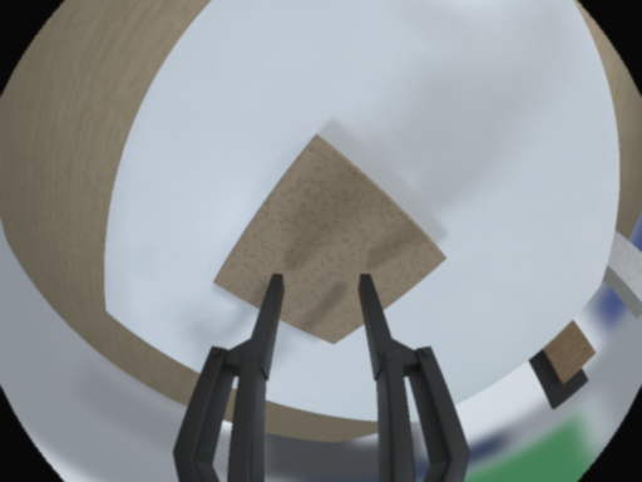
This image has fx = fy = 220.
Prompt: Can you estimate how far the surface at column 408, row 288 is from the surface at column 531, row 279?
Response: 206 mm

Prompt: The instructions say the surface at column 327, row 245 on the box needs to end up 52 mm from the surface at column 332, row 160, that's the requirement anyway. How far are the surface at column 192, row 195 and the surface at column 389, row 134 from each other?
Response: 135 mm

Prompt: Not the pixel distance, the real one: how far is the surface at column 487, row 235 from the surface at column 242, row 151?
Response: 199 mm

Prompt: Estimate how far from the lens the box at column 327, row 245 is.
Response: 129 mm

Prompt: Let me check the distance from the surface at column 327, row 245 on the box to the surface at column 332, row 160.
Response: 50 mm

